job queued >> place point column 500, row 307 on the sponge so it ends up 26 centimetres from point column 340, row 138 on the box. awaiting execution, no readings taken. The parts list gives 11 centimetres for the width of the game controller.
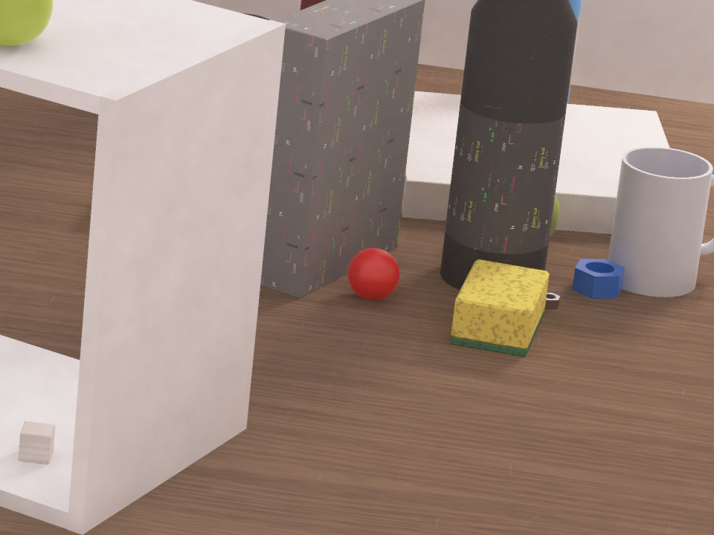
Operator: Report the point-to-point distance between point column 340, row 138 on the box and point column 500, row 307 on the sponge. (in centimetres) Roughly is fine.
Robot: 20
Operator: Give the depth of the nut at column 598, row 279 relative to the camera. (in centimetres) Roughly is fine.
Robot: 278
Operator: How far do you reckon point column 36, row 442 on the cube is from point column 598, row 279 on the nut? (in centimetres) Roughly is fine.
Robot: 62
